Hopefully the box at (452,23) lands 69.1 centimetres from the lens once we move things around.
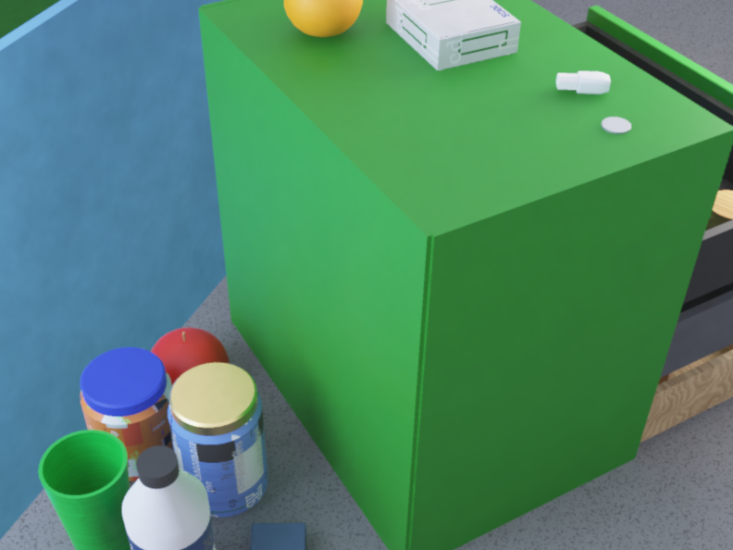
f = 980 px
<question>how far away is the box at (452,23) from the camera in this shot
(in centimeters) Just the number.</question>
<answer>75.8</answer>
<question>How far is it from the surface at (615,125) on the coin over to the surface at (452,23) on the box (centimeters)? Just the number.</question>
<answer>15.5</answer>
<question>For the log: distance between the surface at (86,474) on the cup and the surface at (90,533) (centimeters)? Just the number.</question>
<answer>5.7</answer>
